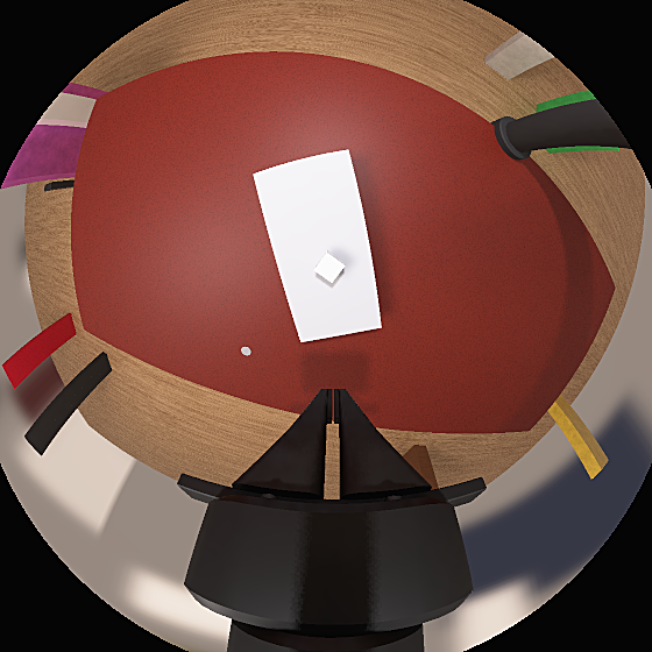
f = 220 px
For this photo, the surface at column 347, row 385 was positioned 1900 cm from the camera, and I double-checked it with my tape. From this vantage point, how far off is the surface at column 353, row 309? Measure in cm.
Looks like 31.5 cm.
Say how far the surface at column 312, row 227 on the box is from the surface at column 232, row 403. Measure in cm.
Estimated: 168.4 cm.
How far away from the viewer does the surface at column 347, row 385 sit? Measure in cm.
1900 cm can't be right. It looks like about 44.8 cm.
